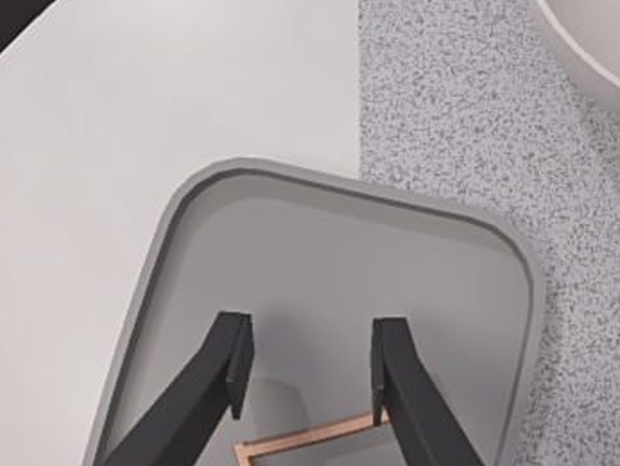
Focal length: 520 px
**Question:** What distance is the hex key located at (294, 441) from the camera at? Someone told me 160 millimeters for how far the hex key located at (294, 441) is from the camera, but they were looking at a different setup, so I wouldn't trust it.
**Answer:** 174 millimeters

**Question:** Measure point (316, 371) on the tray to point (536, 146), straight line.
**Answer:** 126 millimeters

